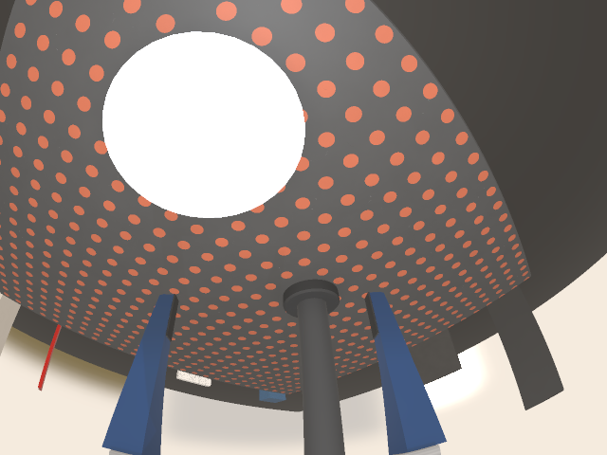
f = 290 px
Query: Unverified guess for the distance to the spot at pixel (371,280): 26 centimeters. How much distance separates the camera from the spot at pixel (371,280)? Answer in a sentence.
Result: In camera coordinates, the spot at pixel (371,280) has a depth of 45.1 centimeters.
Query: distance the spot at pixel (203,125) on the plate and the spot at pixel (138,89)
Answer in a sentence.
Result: Measured point to point, the spot at pixel (203,125) on the plate and the spot at pixel (138,89) are 7 centimeters apart.
